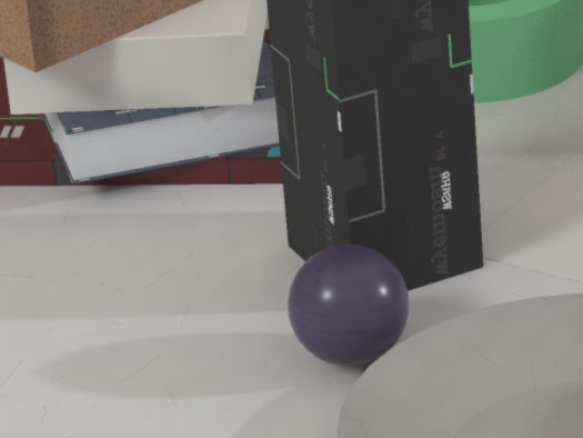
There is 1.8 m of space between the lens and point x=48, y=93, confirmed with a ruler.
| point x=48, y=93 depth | 1.8 m |
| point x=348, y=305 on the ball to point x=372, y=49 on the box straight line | 0.12 m |
